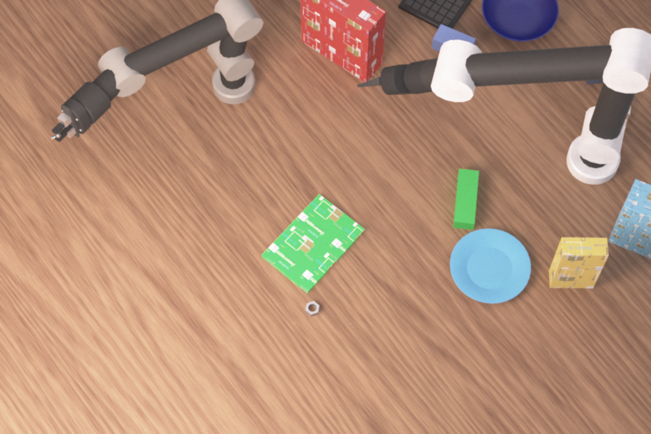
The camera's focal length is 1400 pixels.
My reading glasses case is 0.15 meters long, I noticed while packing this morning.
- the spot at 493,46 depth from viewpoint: 3.06 meters.
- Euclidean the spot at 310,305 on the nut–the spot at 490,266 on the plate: 0.38 meters.
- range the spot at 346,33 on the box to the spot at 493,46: 0.36 meters.
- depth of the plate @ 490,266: 2.84 meters.
